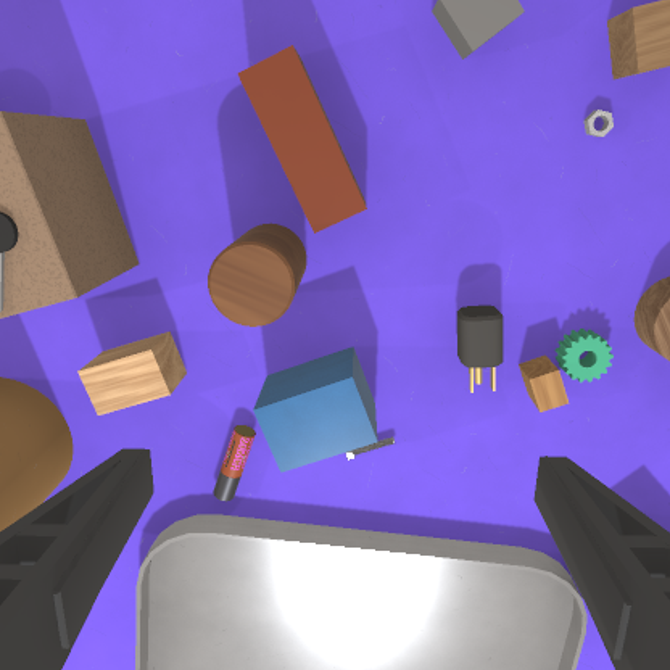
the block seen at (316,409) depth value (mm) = 322
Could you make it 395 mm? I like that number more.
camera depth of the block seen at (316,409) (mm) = 322
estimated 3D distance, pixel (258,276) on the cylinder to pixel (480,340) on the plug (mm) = 134
